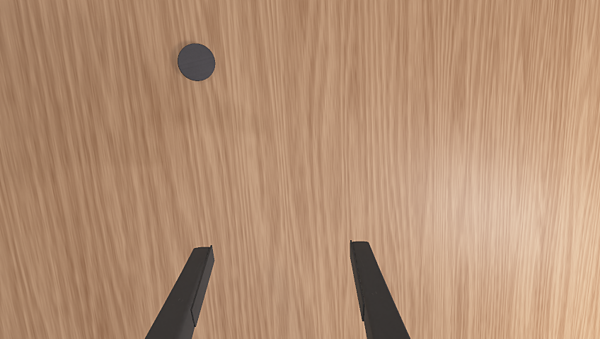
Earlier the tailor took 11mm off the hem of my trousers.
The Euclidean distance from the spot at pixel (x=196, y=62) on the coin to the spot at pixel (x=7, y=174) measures 102mm.
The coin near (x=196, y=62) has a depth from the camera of 205mm.
